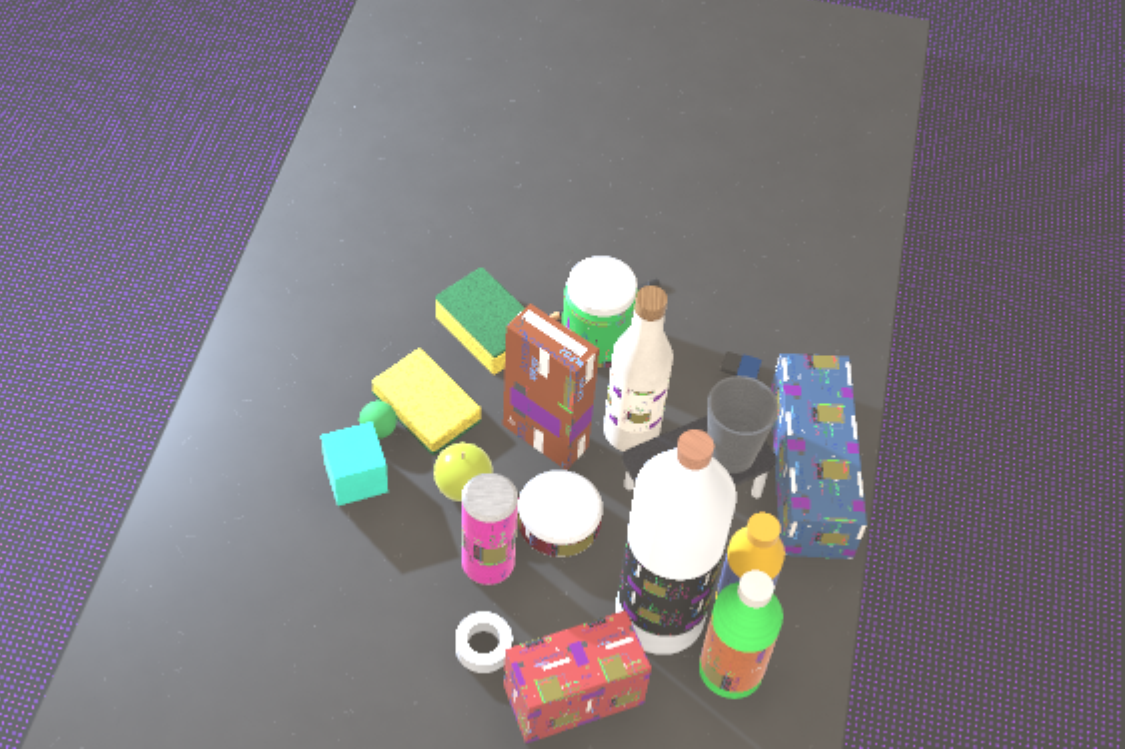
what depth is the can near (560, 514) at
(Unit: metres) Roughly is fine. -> Approx. 1.6 m.
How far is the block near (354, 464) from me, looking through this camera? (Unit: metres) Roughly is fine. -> Approx. 1.6 m.
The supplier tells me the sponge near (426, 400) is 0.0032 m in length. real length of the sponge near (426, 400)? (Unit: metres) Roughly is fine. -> I think there's been a mix-up: it looks like 0.1 m, not 0.0032 m.
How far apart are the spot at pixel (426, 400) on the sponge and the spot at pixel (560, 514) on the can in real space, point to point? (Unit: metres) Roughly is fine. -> Approx. 0.2 m.
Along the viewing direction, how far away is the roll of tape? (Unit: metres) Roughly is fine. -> Approx. 1.5 m.
